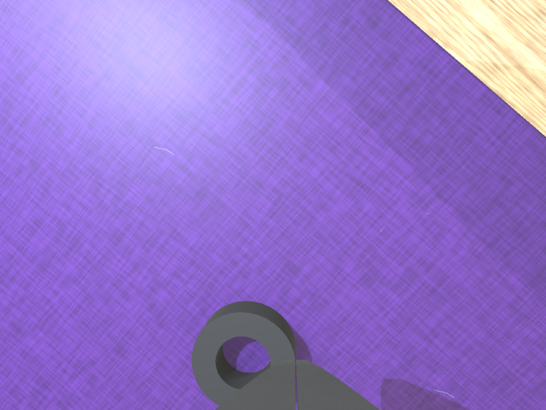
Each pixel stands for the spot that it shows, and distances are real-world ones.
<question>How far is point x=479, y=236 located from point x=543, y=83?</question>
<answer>around 79.1 cm</answer>
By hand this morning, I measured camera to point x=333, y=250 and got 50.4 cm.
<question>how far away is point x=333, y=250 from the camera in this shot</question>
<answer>50.4 cm</answer>
